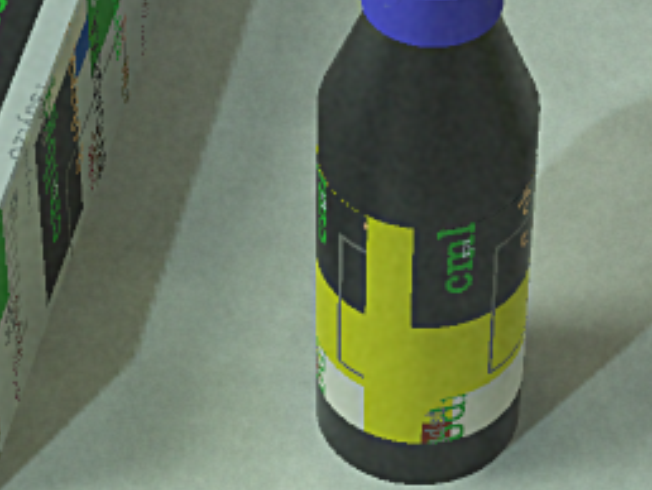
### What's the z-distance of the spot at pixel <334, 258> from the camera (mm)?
782 mm

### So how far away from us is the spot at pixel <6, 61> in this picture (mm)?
823 mm

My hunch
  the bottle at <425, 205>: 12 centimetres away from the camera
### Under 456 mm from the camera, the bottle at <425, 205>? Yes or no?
no

